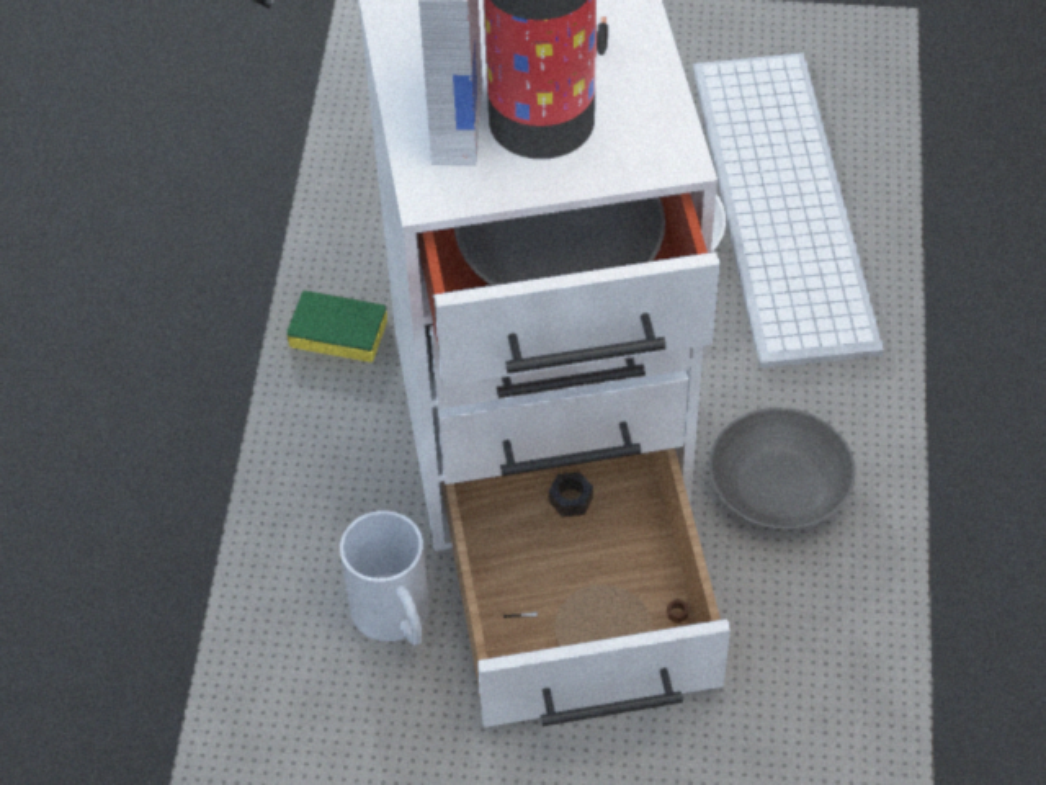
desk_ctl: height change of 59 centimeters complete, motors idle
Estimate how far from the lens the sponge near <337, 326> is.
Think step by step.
True size ~ 9.6 cm
Edge pixels: (292, 317), (381, 334)
Apparent size = sqrt((381 - 292)**2 + (334 - 317)**2) = 91 px
Focal length ~ 2110 px
Depth = focal length * true size / apparent size = 2110 * 9.6 / 91 = 222.6 cm
